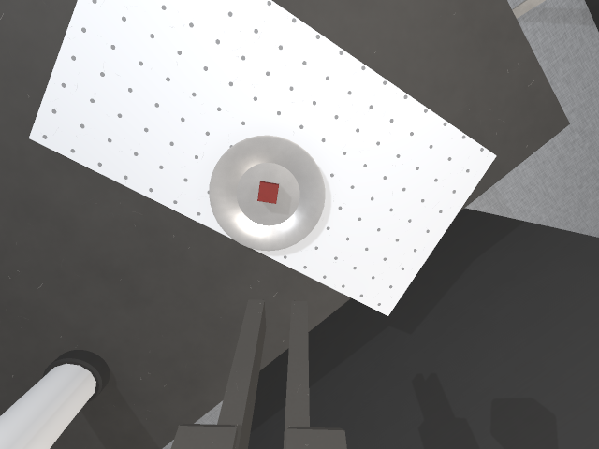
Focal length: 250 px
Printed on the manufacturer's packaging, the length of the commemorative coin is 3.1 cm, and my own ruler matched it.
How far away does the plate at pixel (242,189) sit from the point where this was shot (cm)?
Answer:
38
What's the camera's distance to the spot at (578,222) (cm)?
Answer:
145.6
